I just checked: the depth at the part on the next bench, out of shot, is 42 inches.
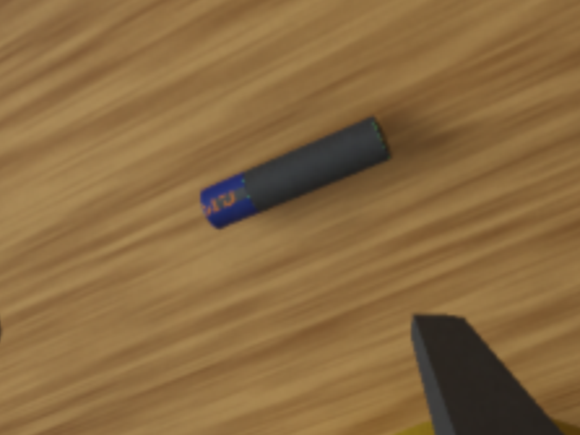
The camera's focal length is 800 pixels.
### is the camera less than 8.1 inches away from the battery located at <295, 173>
Yes

